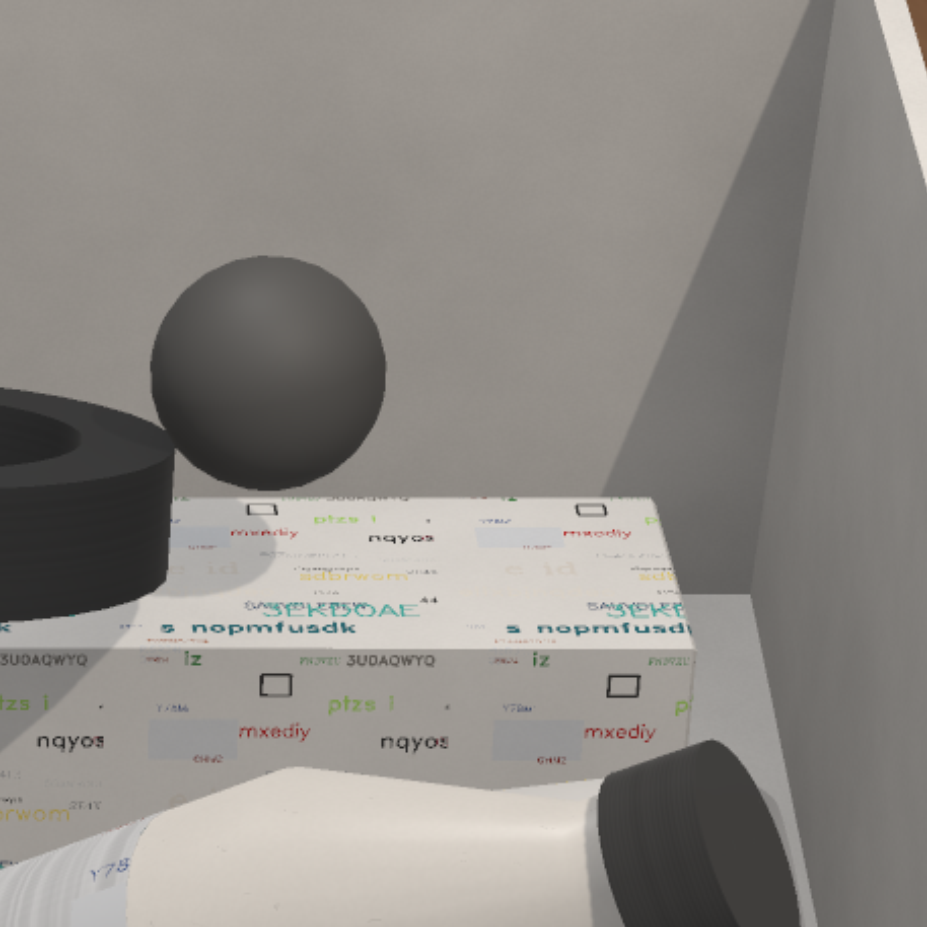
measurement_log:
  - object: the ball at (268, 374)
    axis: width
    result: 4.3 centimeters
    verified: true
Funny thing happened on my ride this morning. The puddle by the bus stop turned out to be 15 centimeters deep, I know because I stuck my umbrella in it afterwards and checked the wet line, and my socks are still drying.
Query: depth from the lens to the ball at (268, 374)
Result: Around 81.6 centimeters
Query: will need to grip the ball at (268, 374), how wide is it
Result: 4.3 centimeters
